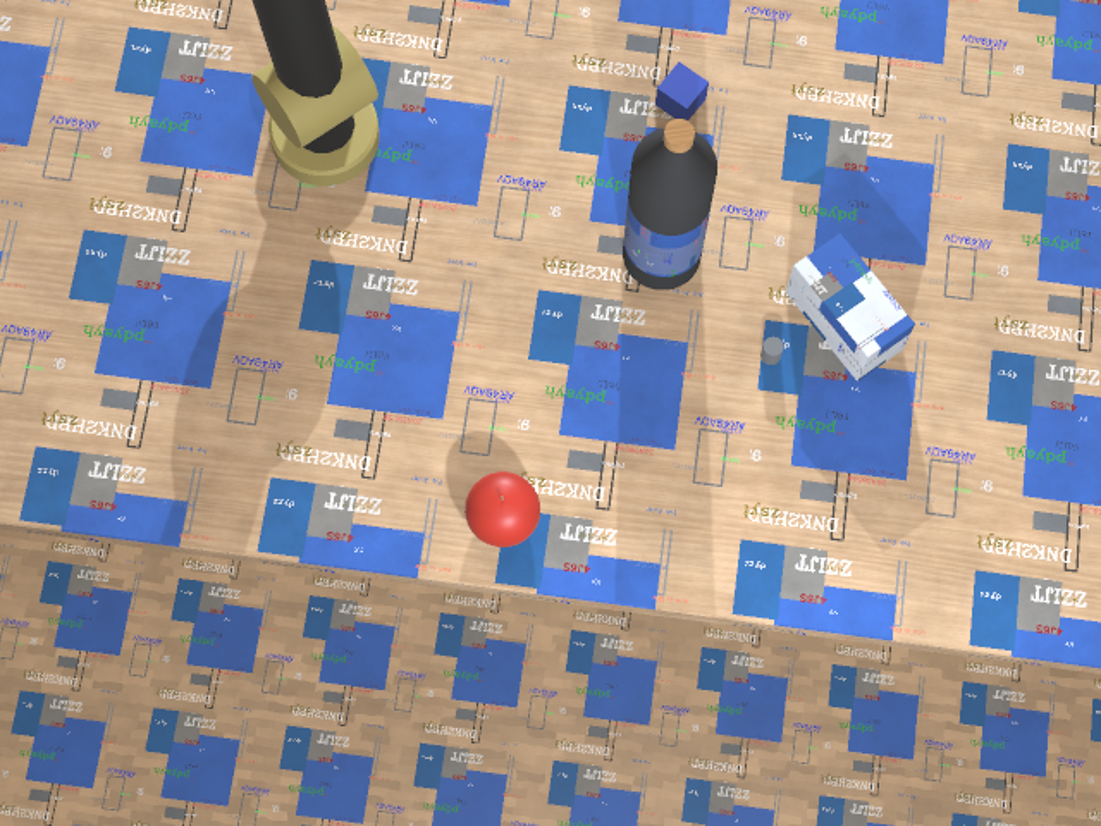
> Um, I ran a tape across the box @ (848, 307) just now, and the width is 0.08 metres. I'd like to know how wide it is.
0.08 metres.
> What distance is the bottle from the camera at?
1.95 metres.
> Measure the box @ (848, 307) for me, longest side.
0.12 metres.
